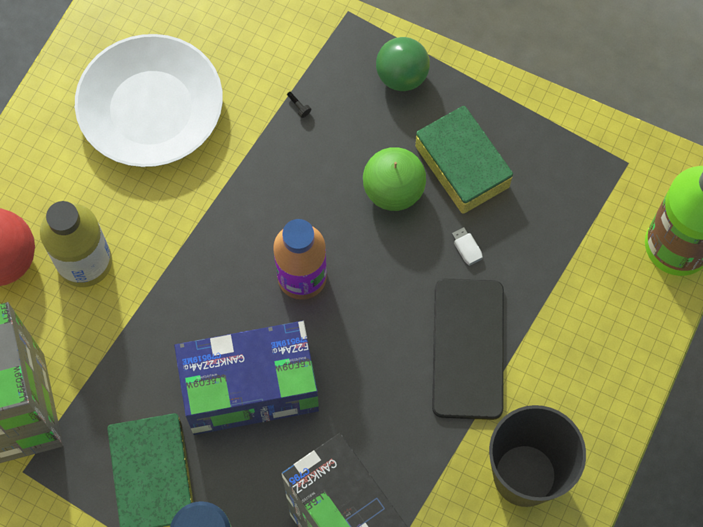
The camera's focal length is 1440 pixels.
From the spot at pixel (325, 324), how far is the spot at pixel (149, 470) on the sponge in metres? approximately 0.2m
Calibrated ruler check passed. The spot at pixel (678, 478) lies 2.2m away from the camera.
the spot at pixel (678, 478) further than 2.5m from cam nope
